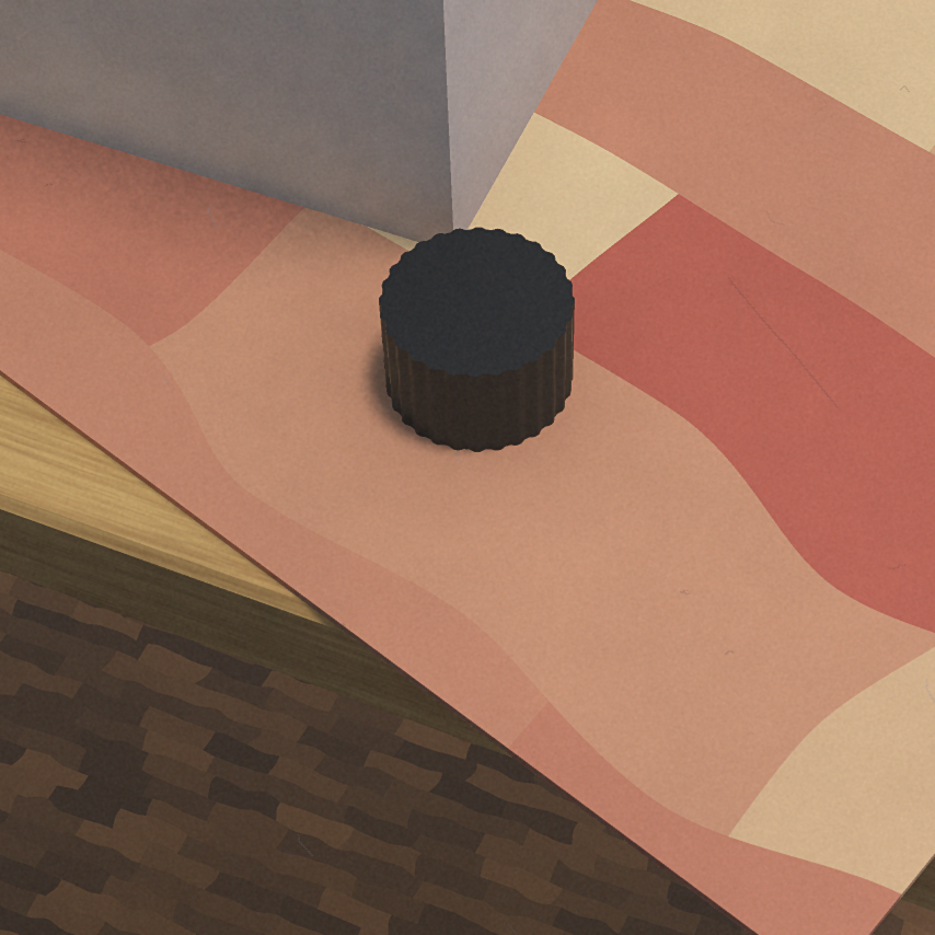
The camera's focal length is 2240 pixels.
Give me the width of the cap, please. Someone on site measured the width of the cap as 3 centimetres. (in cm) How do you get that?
Physical size ~ 3.0 cm (as stated)
Answer: 3.0 cm
